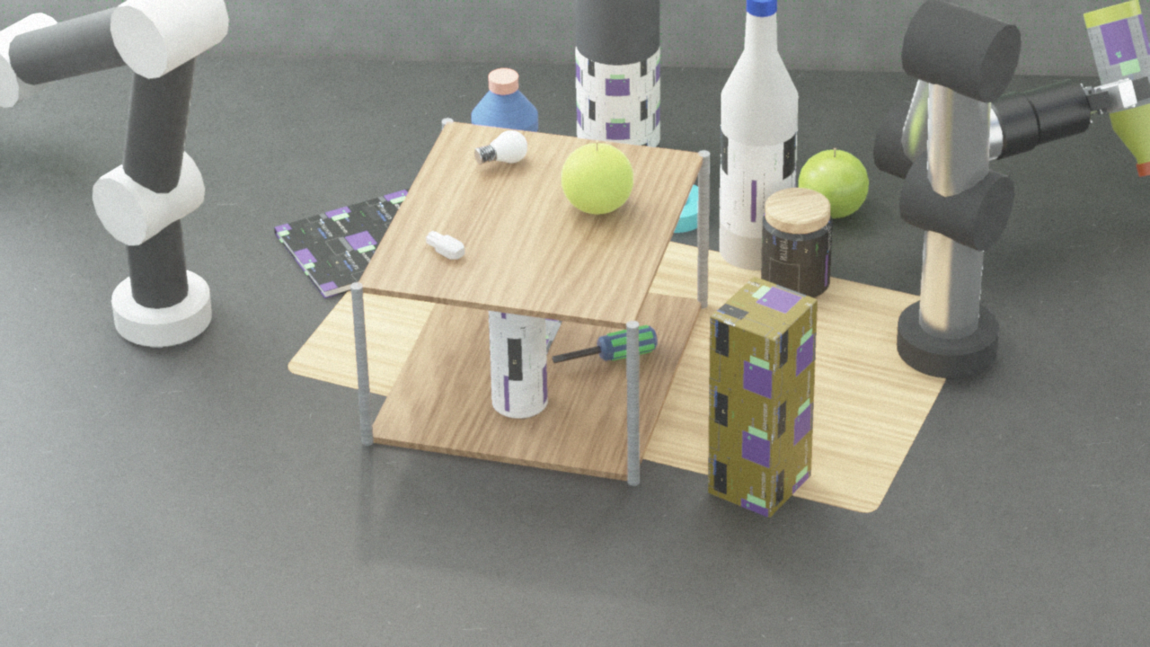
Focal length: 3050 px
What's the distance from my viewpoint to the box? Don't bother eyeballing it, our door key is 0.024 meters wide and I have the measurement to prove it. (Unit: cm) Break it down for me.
Physical size ≈ 9.8 cm
Opposite edges: (709, 395), (813, 399)
Size in pixels = √((813 - 709)² + (399 - 395)²) = 104 px
Depth = focal length × physical size / size in pixels = 3050 × 9.8 / 104 = 287.4 cm
